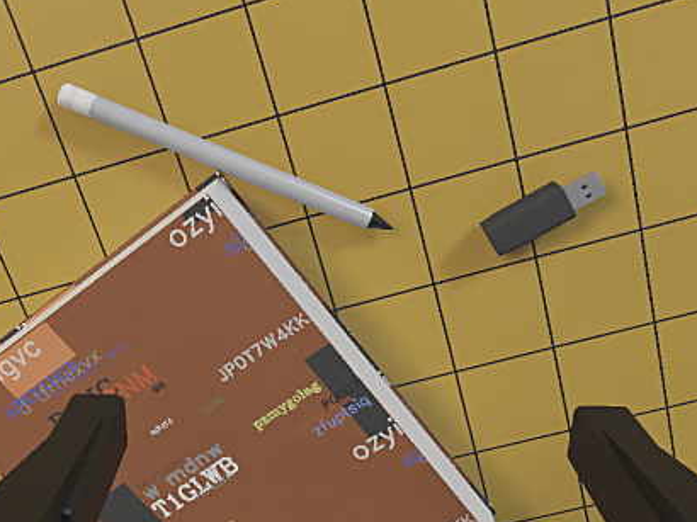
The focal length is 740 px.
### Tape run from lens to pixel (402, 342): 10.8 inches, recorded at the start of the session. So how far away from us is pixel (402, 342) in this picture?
10.8 inches

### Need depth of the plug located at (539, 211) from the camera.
9.8 inches

